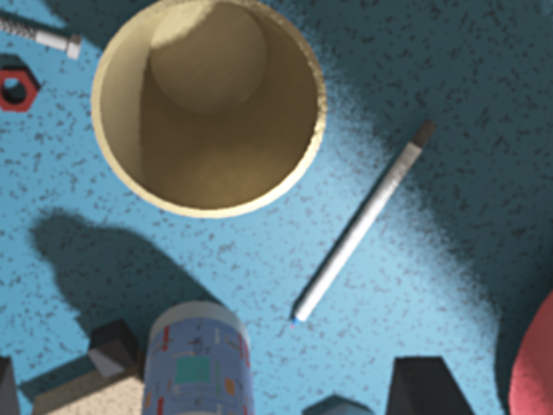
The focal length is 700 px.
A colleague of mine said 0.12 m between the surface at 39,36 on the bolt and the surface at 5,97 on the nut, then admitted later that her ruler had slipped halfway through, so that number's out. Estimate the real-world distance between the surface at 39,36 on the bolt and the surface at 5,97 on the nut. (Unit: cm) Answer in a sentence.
The distance is about 3.4 centimeters.

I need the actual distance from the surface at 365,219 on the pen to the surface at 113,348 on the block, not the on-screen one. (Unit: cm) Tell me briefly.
Somewhere around 15 centimeters.

